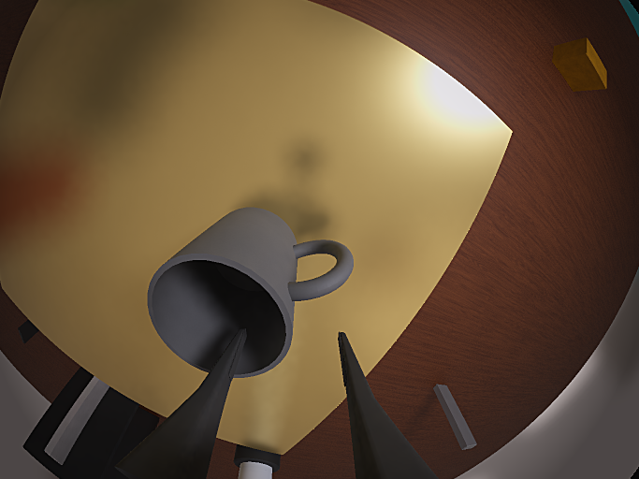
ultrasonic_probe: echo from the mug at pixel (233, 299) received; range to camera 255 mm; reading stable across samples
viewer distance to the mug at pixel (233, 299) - 255 mm
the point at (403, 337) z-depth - 1479 mm
